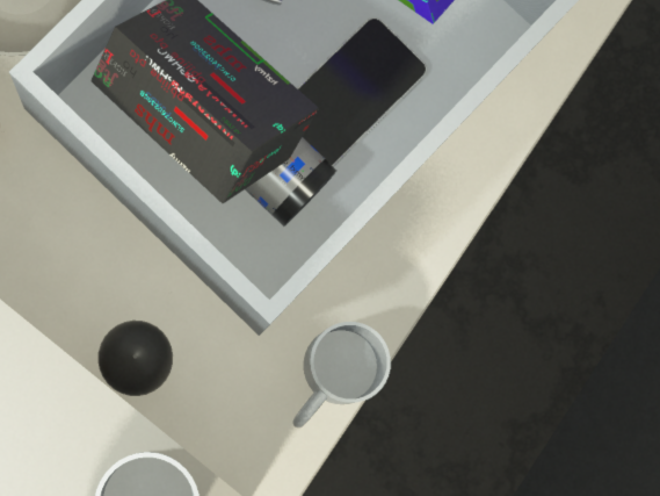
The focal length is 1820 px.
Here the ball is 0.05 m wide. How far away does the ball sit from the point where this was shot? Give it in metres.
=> 1.22
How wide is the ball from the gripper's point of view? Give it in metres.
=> 0.05
